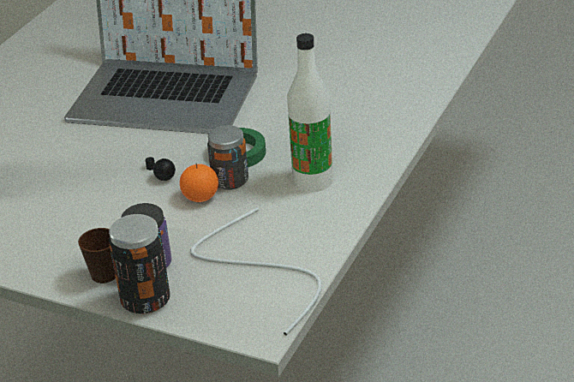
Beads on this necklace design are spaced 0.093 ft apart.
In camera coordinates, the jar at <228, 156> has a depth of 7.2 ft.
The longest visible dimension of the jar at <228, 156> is 0.4 ft.
